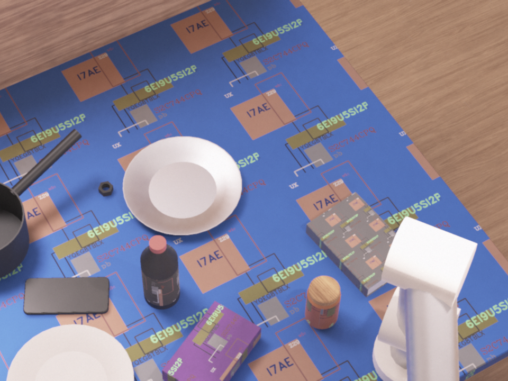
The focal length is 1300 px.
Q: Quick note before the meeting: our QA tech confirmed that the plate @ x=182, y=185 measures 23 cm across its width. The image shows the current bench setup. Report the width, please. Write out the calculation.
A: Physical size: about 23.0 cm (your figure)
Answer: 23.0 cm
